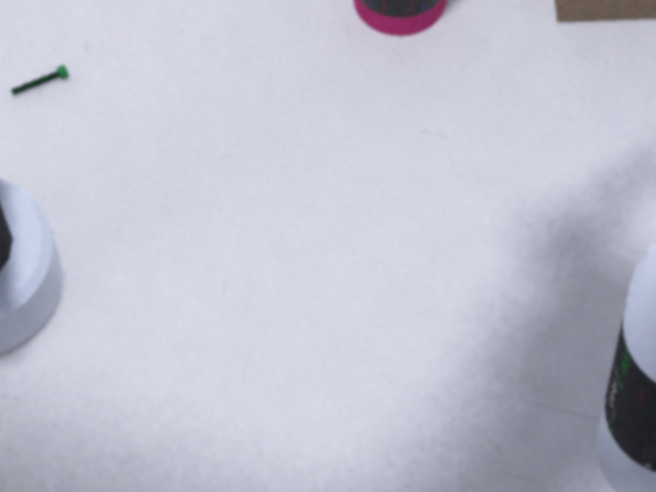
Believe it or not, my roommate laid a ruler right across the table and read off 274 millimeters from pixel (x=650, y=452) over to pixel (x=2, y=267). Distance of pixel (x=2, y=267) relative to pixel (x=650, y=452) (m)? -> 0.274 m
